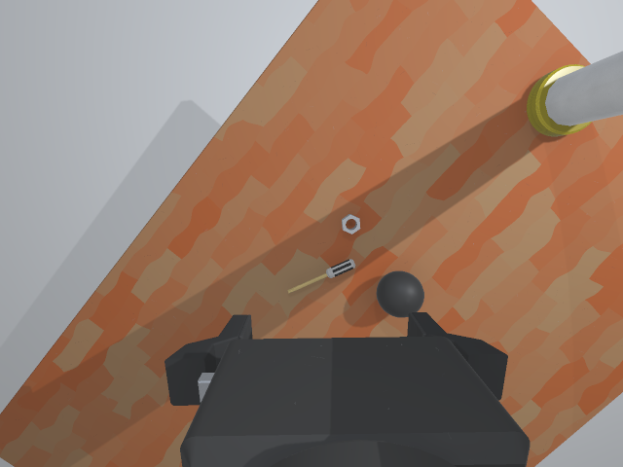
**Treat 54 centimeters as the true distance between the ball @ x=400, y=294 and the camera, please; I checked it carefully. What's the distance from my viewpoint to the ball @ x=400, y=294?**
54 centimeters

